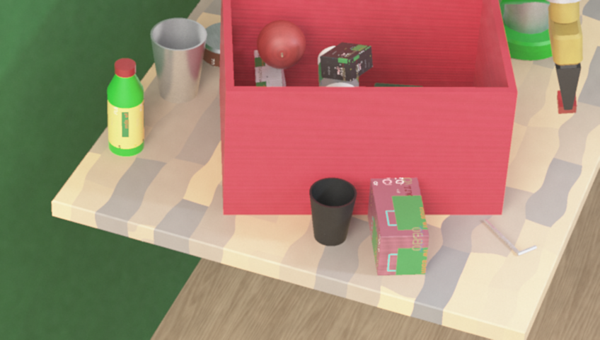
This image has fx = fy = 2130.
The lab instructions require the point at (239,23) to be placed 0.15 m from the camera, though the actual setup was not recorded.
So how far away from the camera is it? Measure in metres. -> 3.19
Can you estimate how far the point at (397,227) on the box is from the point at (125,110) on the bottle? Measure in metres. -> 0.45
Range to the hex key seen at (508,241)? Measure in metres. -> 3.01
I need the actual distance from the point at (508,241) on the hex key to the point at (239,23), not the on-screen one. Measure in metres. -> 0.53
